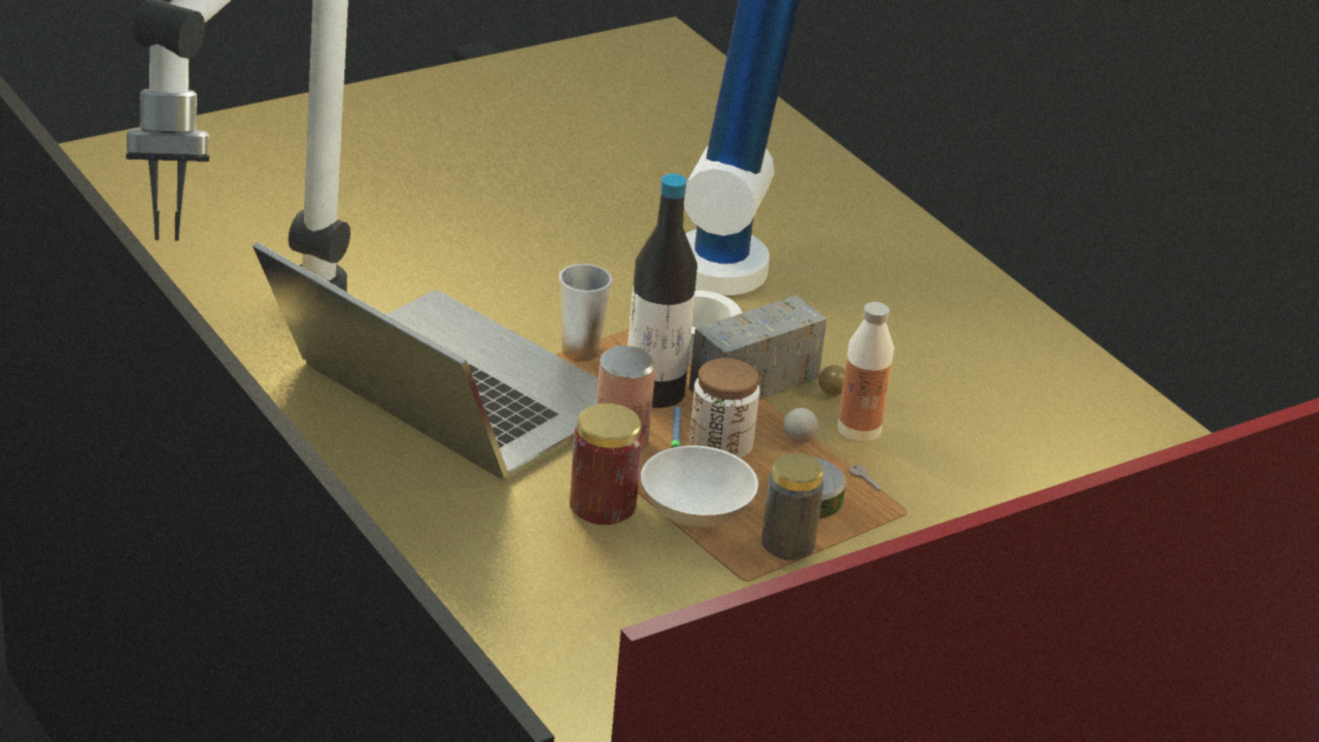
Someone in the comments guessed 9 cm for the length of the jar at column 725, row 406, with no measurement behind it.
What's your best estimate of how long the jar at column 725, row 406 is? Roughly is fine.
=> 11 cm
